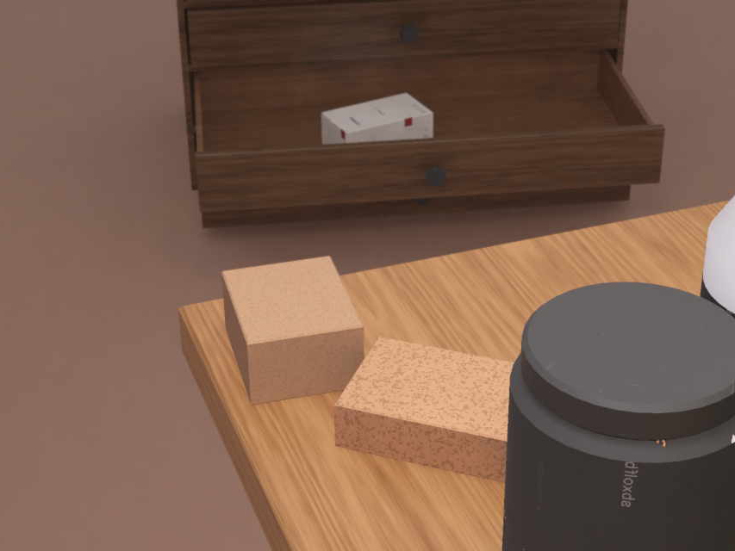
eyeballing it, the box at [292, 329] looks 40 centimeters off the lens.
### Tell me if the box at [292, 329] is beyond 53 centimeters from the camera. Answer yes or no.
Yes

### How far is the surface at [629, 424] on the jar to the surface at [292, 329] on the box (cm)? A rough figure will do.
22 centimeters

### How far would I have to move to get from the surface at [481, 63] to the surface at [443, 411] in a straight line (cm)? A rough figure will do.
170 centimeters

